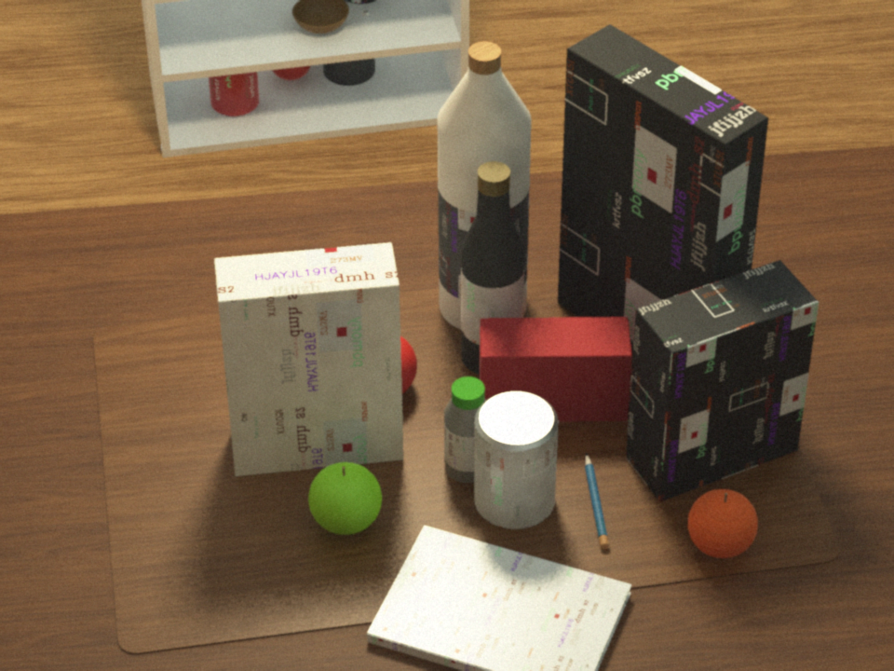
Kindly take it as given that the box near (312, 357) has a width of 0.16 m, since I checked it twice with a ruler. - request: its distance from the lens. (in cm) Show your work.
Real span ~ 16.0 cm (given)
Edges: (225, 367), (401, 351)
Apparent span = sqrt((401 - 225)**2 + (367 - 351)**2) = 177 px
Focal length ~ 2310 px
Depth = focal length * real span / apparent span = 2310 * 16.0 / 177 = 208.8 cm
